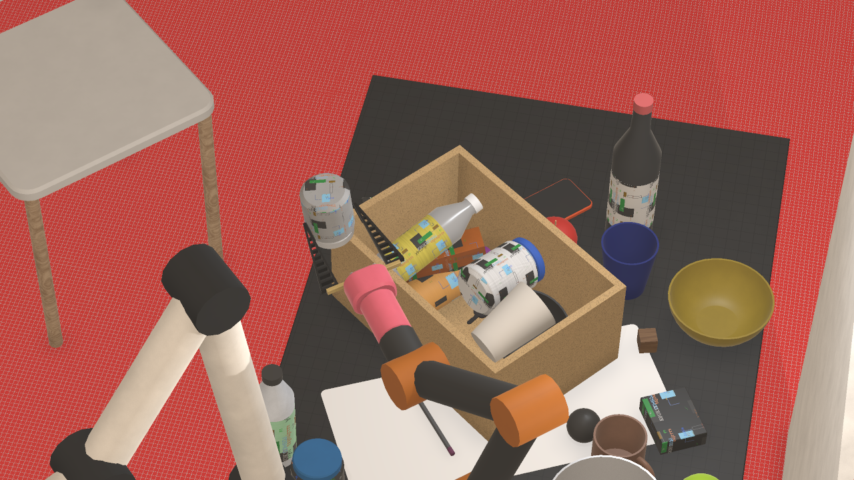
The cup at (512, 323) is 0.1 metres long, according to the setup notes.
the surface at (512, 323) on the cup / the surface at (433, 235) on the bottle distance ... 0.2 metres
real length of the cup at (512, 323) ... 0.1 metres
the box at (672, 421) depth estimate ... 3 metres
